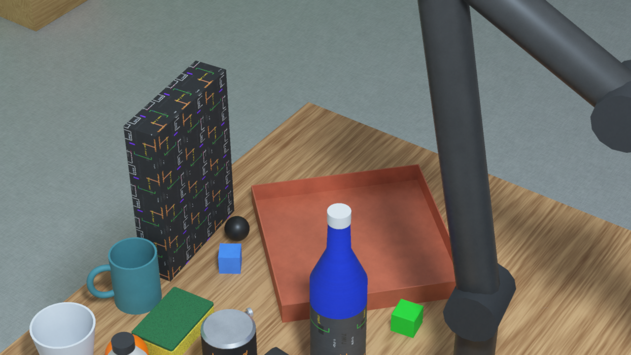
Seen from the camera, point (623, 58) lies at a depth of 13 feet.
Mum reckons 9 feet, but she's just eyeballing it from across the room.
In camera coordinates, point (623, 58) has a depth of 13 feet.
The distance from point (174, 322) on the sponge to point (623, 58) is 8 feet.
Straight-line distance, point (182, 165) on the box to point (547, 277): 2 feet.
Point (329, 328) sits 5 feet from the camera.
